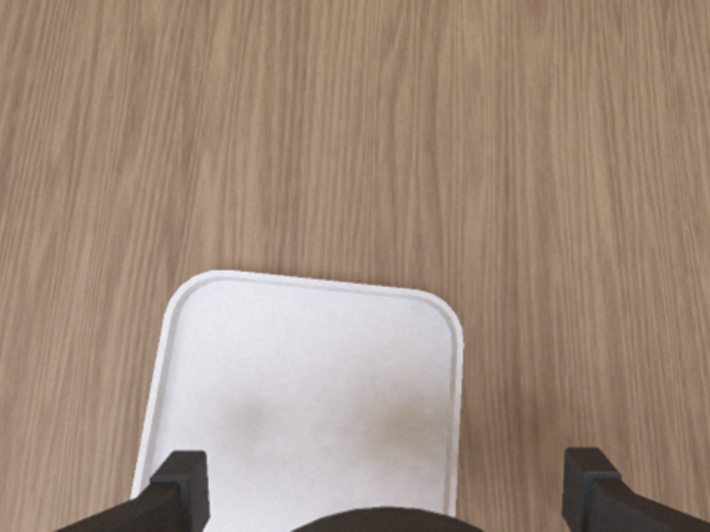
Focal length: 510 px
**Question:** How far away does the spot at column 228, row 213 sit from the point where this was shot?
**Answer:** 22.6 cm

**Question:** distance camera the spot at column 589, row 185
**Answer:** 23.9 cm

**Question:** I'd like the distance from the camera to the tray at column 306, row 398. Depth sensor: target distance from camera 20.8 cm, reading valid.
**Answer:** 20.8 cm

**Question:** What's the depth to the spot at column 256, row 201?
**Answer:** 22.8 cm

